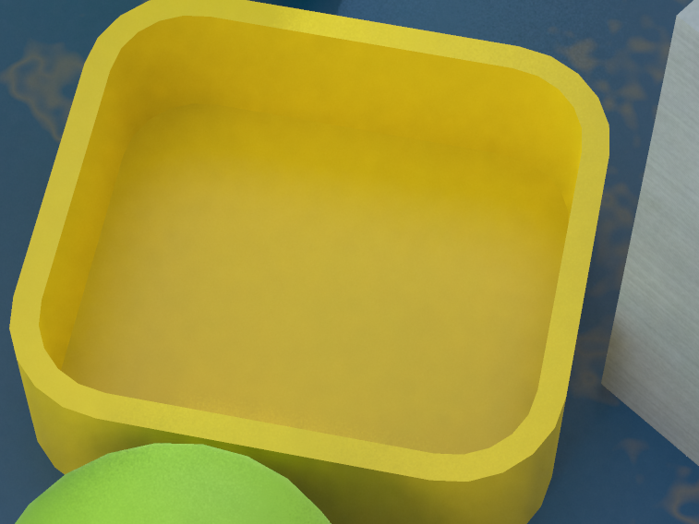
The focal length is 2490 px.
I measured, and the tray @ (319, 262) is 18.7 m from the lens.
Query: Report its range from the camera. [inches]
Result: Roughly 18.7 in. The 18.7 m figure must have the wrong number or unit.
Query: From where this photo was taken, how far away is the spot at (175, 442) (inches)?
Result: 16.8 in
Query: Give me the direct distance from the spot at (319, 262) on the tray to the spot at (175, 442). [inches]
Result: 2.4 in
